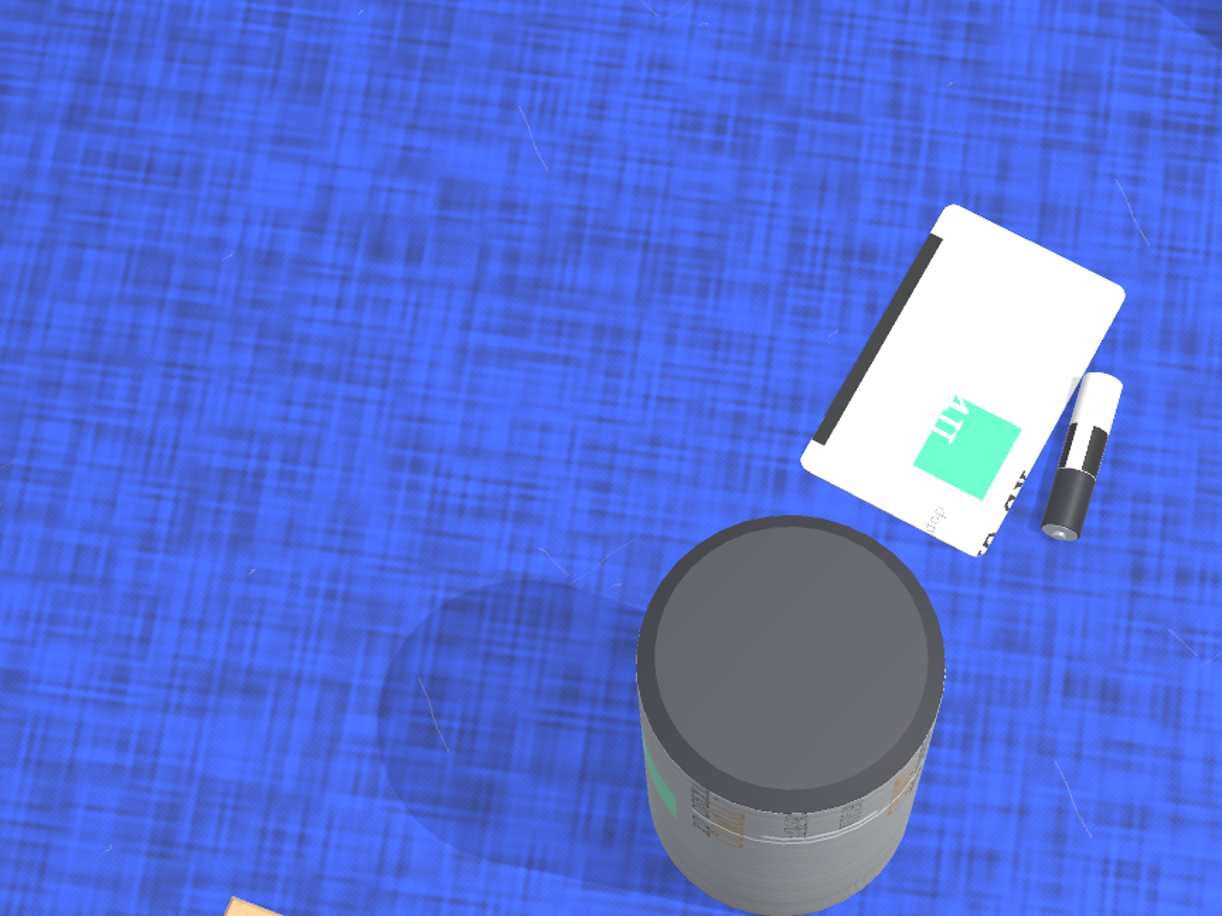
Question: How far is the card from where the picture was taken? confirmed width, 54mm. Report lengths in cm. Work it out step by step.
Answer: Physical size = 5.4 cm (as stated)
Opposite edges: (874, 329), (1053, 428)
Size in pixels = √((1053 − 874)² + (428 − 329)²) = 205 px
Focal length ≈ 2930 px
Depth = focal length × physical size / size in pixels = 2930 × 5.4 / 205 = 77.2 cm
